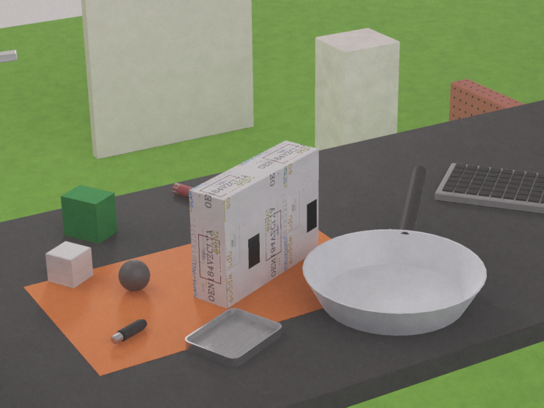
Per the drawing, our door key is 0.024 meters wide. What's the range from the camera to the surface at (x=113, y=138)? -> About 4.57 meters.
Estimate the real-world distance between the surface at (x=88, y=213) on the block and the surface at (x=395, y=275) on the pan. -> About 0.45 meters.
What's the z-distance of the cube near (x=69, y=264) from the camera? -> About 1.65 meters.
